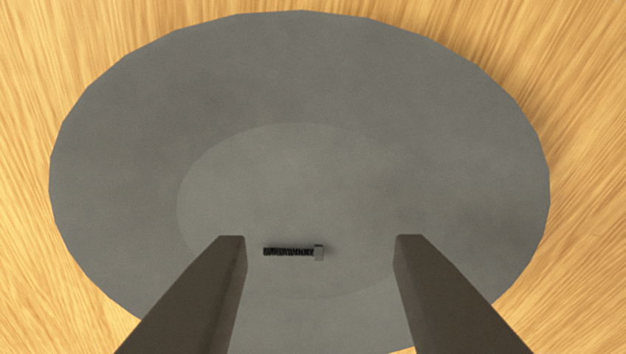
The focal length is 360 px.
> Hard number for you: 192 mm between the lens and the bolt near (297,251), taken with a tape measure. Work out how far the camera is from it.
192 mm.
